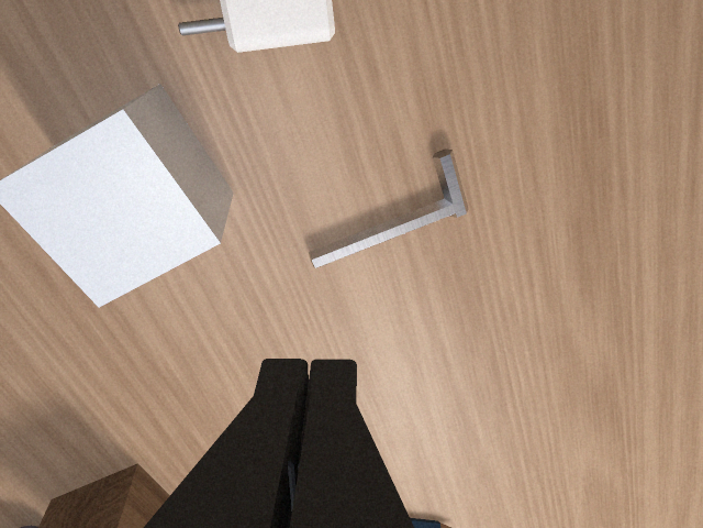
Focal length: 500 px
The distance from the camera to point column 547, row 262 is 261 millimetres.
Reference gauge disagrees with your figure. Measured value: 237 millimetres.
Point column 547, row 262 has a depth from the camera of 237 millimetres.
